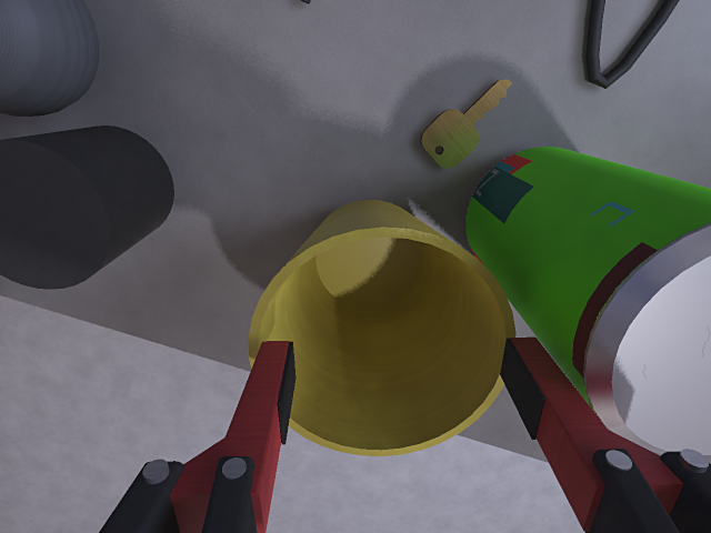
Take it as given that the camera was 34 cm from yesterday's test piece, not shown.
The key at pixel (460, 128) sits 19 cm from the camera.
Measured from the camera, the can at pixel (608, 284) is 10 cm away.
